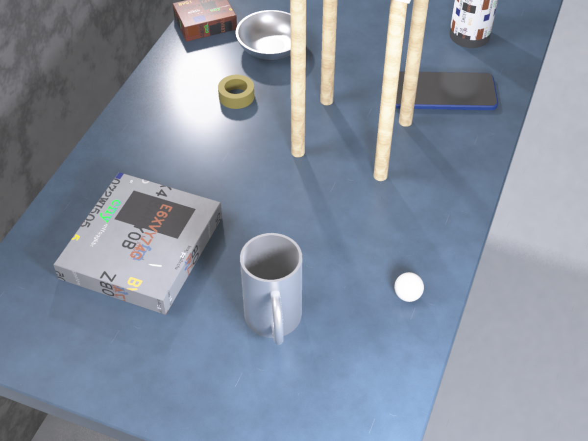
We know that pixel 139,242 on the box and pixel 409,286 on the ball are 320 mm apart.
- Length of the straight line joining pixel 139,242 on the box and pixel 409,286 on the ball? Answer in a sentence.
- As the crow flies, pixel 139,242 on the box to pixel 409,286 on the ball is 320 mm.
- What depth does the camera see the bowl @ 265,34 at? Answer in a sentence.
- Relative to the camera, the bowl @ 265,34 sits at a depth of 1337 mm.
